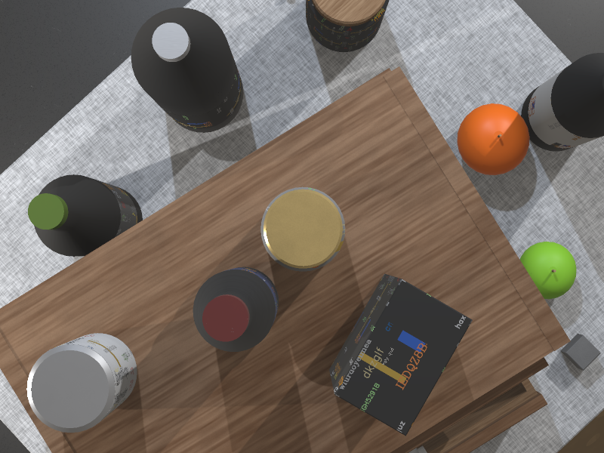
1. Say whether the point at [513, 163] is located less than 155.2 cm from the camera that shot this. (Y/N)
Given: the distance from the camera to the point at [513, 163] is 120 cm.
Y
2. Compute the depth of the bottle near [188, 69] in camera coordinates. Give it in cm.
97.9
